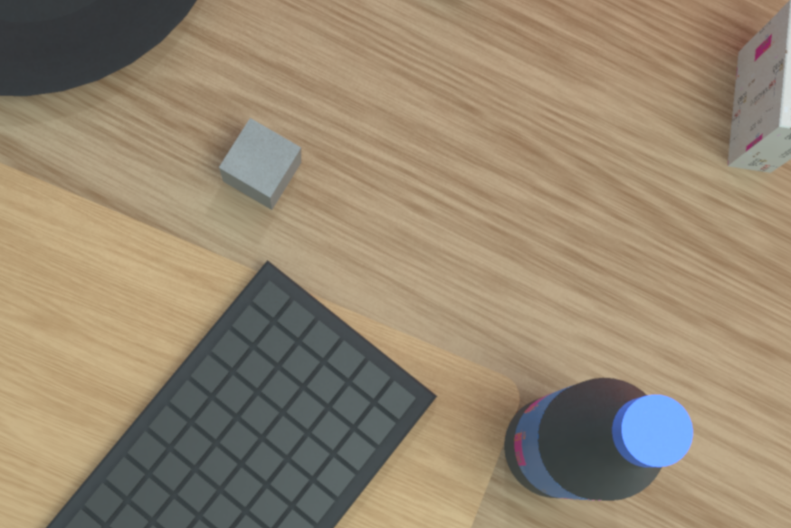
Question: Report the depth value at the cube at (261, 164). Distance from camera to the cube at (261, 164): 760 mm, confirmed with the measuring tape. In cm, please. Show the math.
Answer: Depth: about 76.0 cm (as stated)
So the depth is 76.0 cm.
